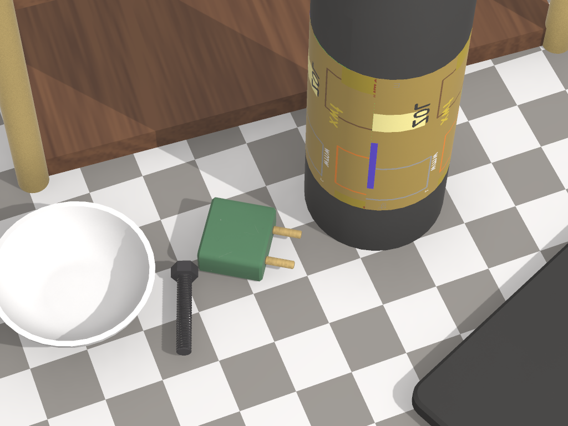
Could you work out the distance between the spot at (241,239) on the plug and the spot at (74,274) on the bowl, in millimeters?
89
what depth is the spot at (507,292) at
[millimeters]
855
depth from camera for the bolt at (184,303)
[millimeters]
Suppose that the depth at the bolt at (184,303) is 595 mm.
595
